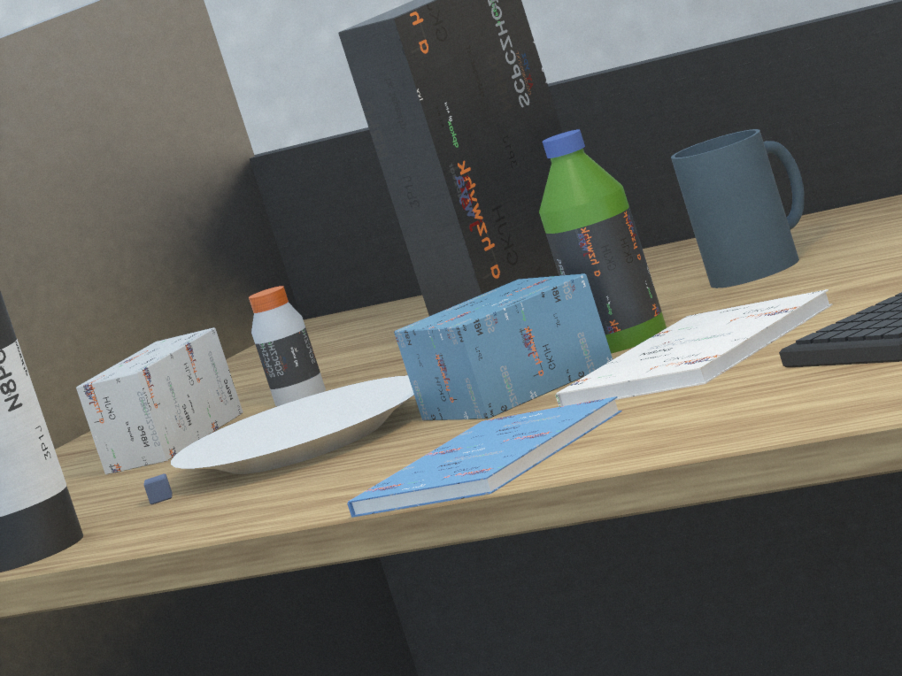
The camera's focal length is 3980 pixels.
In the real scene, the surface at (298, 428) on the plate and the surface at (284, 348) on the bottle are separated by 0.16 m, point to point.
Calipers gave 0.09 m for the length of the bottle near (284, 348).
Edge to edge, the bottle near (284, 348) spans 0.04 m.
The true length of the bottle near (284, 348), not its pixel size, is 0.09 m.
